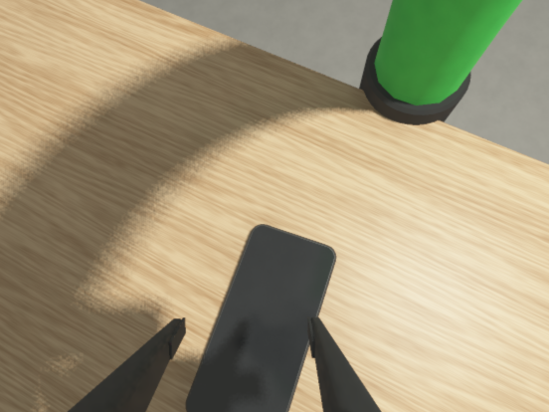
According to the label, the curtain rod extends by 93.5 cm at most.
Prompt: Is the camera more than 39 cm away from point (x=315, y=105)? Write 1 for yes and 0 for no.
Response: 0

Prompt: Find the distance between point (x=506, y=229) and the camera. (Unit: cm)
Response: 27.5 cm

